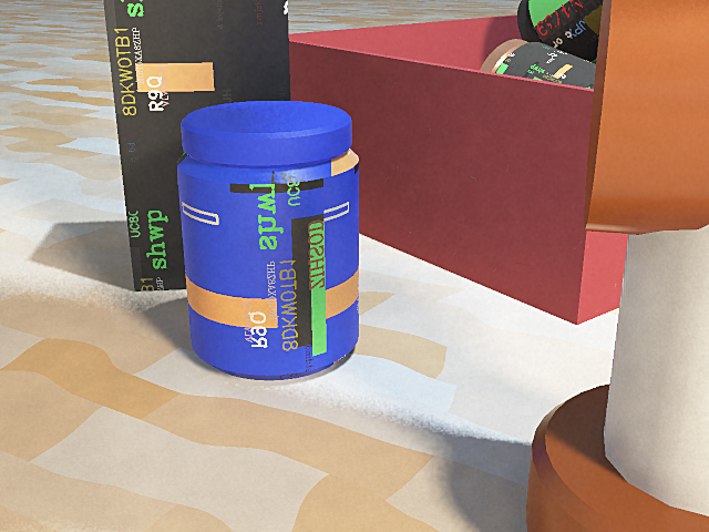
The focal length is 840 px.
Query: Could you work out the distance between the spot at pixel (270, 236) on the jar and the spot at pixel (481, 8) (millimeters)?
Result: 2087
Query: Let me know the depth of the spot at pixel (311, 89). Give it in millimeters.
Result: 577
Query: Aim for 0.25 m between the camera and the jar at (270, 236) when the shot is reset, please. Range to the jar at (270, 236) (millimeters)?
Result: 352
